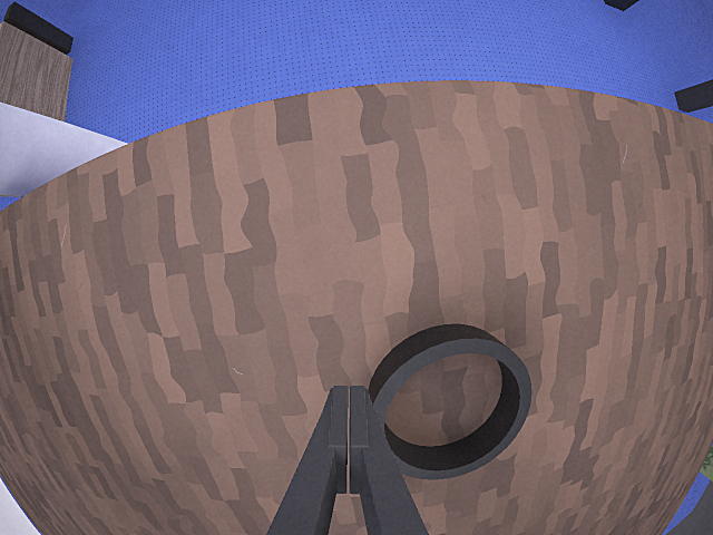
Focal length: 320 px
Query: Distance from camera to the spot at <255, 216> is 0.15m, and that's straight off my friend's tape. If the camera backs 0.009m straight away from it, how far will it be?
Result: 0.159m
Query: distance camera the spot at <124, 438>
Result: 0.166m
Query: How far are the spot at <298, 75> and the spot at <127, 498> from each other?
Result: 1.201m
